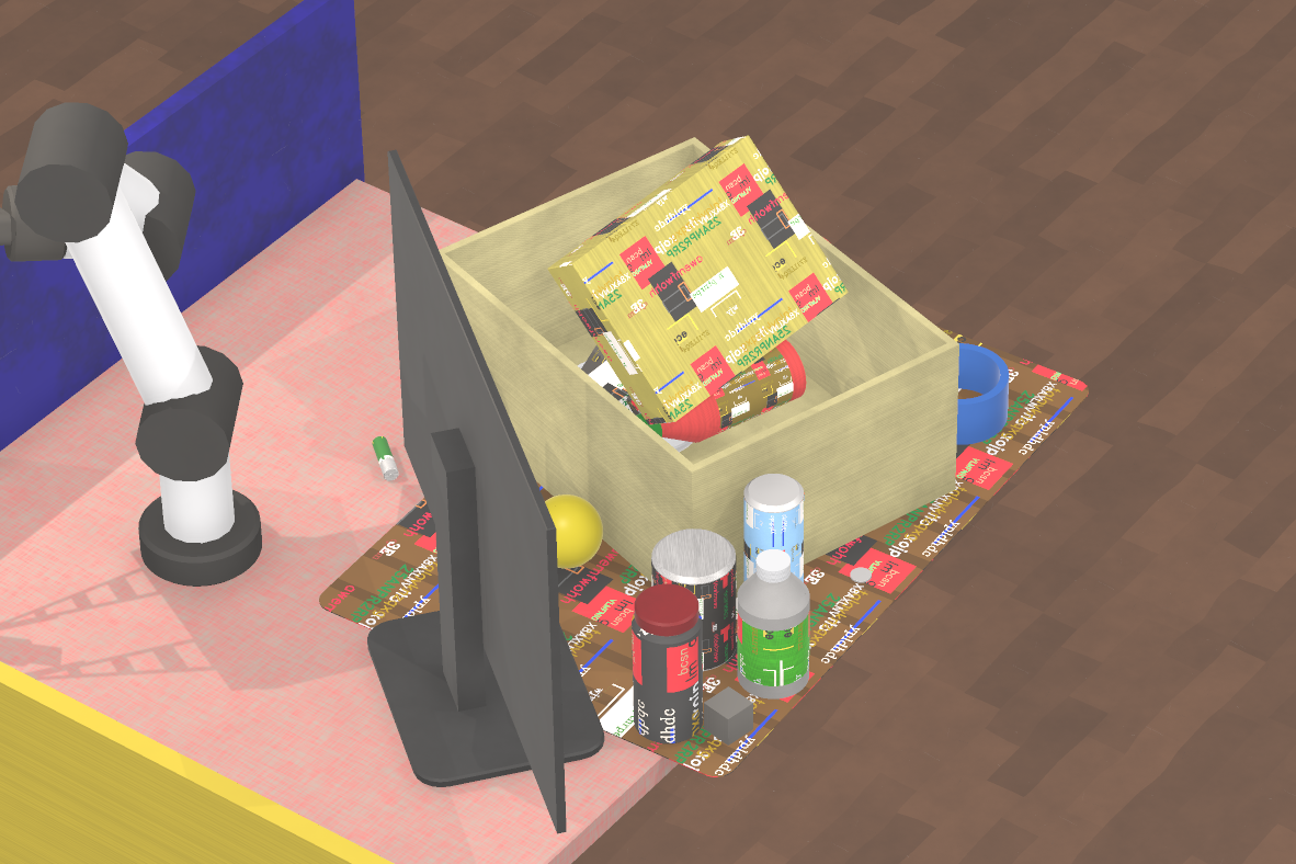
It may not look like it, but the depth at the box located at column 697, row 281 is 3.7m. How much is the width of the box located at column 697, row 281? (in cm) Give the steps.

Distance from the camera ~ 370.0 cm, as given
Endpoints: (602, 351), (795, 210)
Size in the image = sqrt((795 - 602)**2 + (351 - 210)**2) = 239 px
Focal length ~ 5260 px
True size = distance from the camera * size in the image / focal length = 370.0 * 239 / 5260 = 16.8 cm
